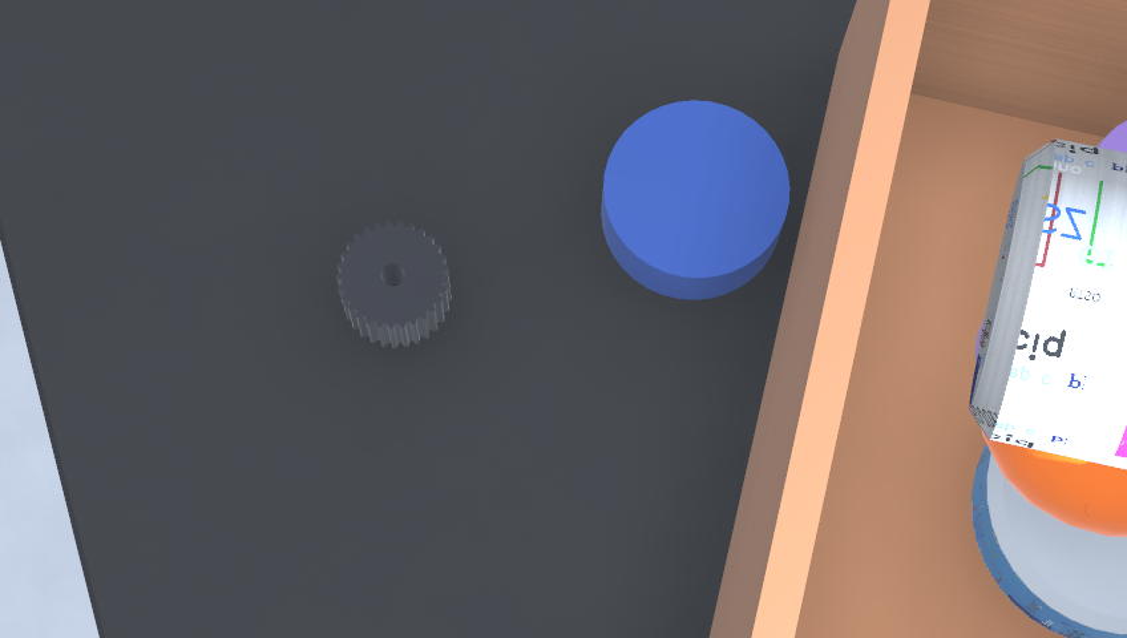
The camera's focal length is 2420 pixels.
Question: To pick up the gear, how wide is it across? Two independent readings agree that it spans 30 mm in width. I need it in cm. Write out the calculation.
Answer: Real size = 3.0 cm (from the question)
So the width is 3.0 cm.
